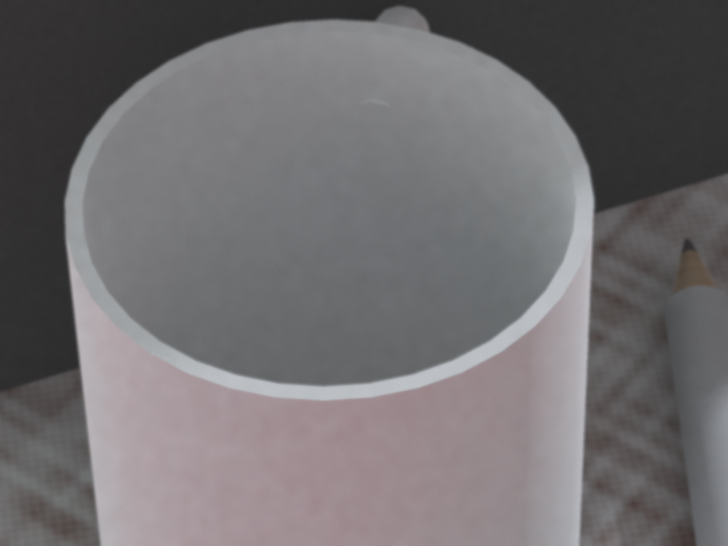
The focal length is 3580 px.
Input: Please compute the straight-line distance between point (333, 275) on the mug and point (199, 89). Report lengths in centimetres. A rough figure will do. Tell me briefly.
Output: Around 6cm.
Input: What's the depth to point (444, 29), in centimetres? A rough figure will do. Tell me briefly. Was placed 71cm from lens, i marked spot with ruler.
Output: It's 71cm, as stated.
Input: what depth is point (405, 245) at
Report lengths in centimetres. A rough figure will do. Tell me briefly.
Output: The depth is 69cm.
